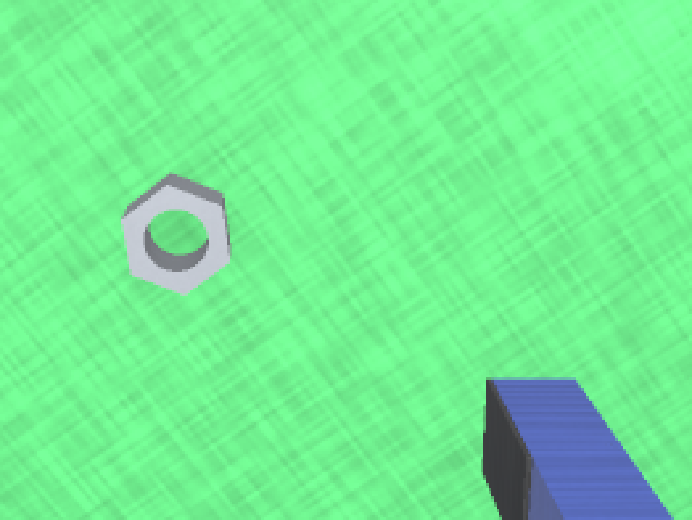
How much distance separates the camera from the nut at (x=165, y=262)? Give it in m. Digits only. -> 0.158
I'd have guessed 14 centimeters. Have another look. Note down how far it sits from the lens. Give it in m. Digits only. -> 0.158
